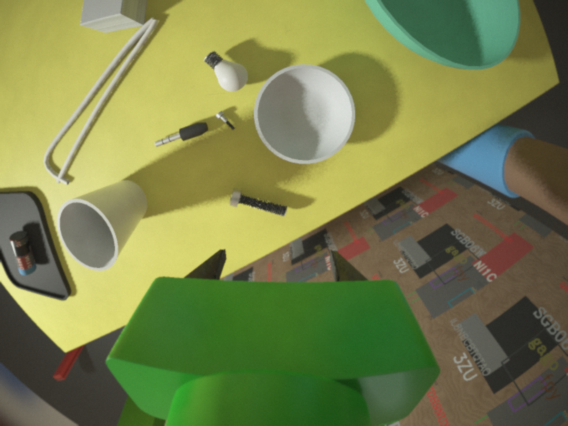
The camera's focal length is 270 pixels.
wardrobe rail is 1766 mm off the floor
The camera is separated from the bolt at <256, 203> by 261 mm.
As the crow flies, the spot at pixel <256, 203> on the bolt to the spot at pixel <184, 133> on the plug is 96 mm.
